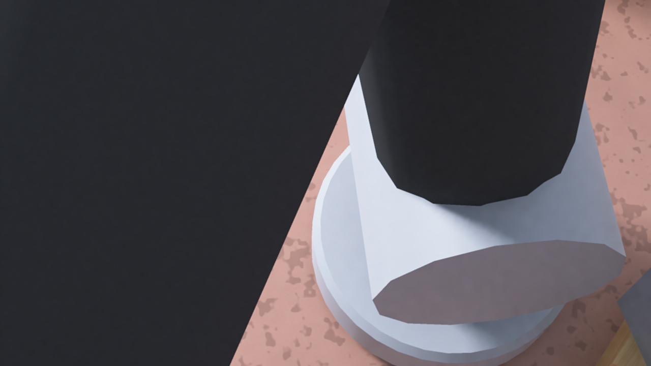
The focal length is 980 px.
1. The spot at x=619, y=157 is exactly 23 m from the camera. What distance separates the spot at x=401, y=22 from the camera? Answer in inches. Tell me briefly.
About 10.7 inches from the camera.
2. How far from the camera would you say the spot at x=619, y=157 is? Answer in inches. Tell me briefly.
About 22.7 inches, going by the photo. Is 23 m a typo?
